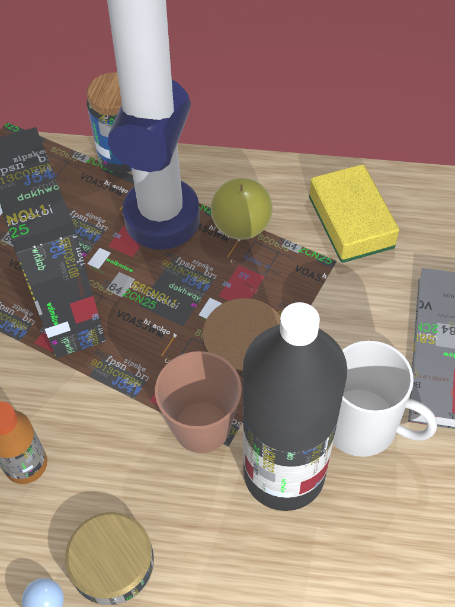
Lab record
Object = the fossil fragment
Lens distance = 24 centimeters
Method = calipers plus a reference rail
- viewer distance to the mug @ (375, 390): 96.3 centimeters.
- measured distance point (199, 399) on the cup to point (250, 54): 143.7 centimeters.
